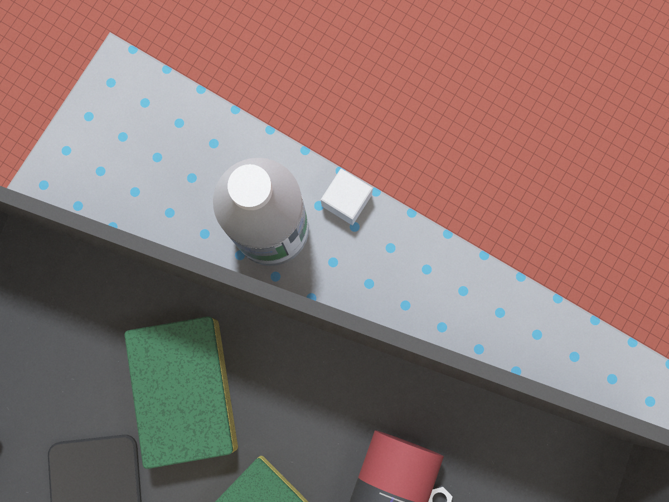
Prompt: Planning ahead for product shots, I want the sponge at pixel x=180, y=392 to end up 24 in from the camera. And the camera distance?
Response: about 29.3 in

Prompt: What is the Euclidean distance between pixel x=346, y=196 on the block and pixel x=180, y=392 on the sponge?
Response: about 8.4 in

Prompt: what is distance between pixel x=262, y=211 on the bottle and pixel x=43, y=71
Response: about 51.4 in

